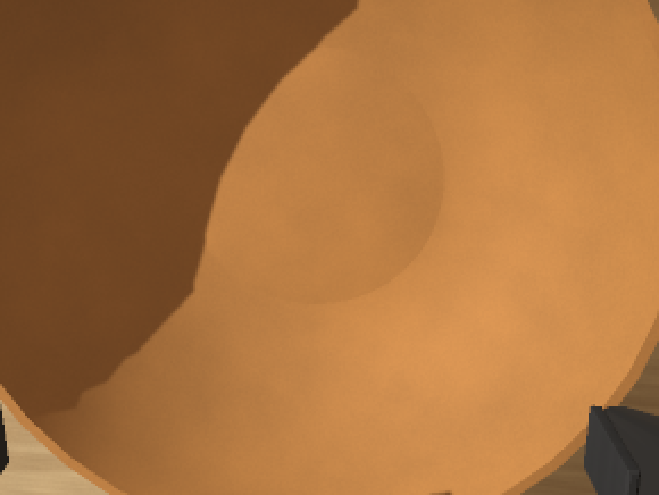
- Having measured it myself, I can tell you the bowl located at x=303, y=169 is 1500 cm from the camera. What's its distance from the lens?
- I think there's been a mix-up: it looks like 24.4 cm, not 1500 cm.
